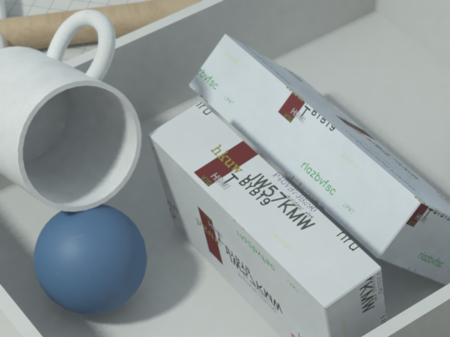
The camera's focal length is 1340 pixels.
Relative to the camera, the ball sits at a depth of 76.3 cm.
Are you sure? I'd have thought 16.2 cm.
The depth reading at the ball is 76.3 cm.
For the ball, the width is 6.5 cm.
